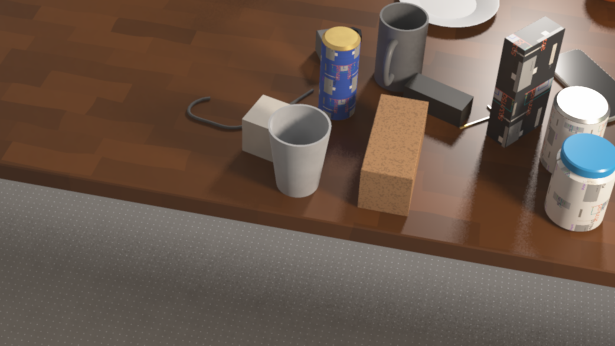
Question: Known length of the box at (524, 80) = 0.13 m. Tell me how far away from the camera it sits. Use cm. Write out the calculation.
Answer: Physical span: about 13.0 cm (as stated)
Endpoints: (508, 145), (538, 19)
Apparent span = sqrt((538 - 508)^2 + (145 - 19)^2) = 130 px
Focal length: about 1020 px
Depth = focal length * physical span / apparent span = 1020 * 13.0 / 130 = 102.0 cm
